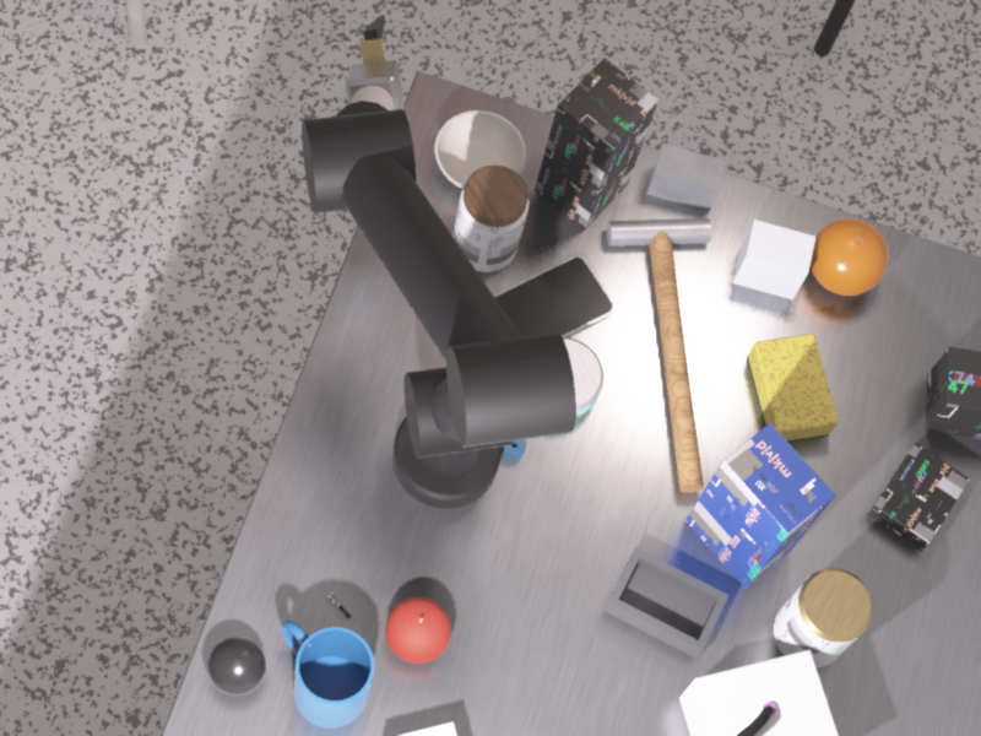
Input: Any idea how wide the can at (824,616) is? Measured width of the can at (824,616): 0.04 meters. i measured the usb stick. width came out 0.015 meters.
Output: 0.04 meters.
